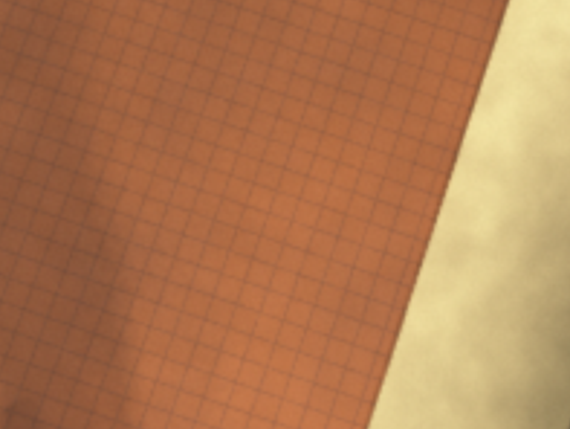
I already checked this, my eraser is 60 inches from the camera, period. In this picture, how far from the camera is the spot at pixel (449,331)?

47.4 inches.

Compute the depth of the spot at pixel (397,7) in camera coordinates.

21.4 inches.

